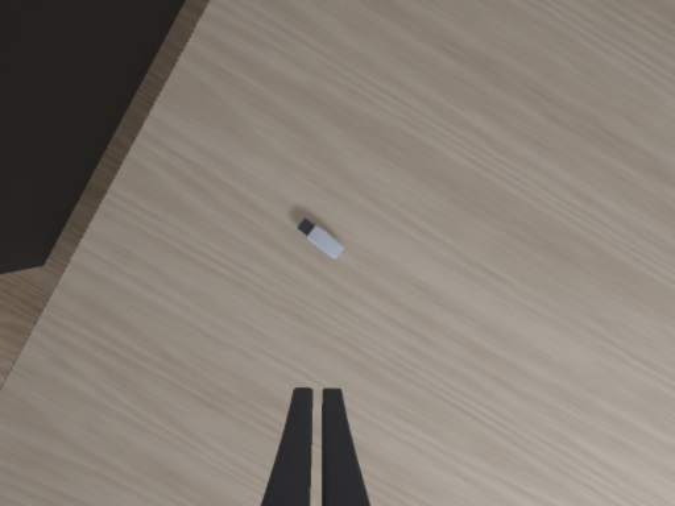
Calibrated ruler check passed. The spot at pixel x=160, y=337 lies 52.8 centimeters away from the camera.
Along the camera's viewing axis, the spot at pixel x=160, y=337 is 52.8 centimeters out.
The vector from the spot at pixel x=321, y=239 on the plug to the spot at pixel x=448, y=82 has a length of 20.7 centimeters.
